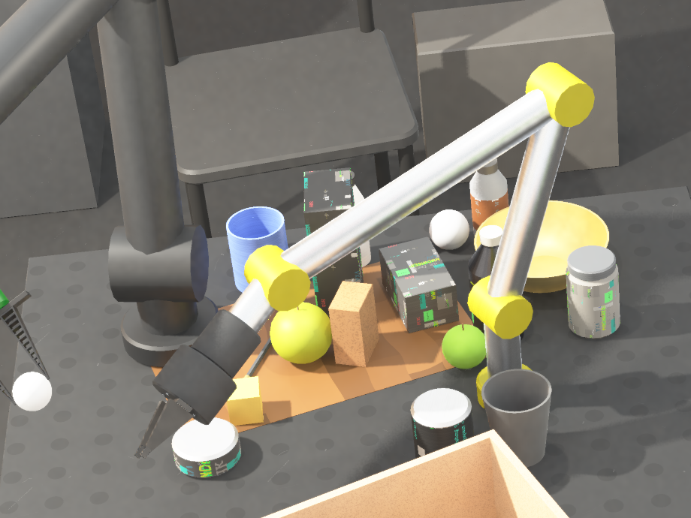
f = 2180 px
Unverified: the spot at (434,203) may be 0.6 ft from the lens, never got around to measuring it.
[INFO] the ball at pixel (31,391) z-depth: 7.8 ft
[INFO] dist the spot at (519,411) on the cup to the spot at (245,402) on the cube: 1.2 ft
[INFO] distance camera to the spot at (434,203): 14.8 ft
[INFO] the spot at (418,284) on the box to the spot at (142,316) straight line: 1.2 ft
